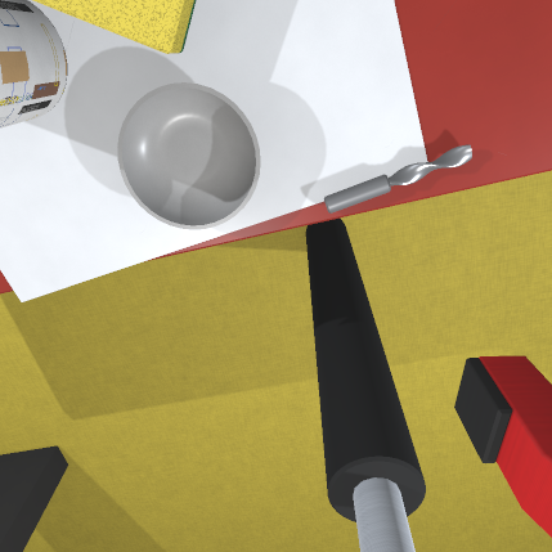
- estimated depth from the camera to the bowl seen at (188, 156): 34 centimeters.
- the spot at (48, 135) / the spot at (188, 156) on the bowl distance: 10 centimeters.
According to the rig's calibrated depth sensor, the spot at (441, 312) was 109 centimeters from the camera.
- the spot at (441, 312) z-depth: 109 centimeters.
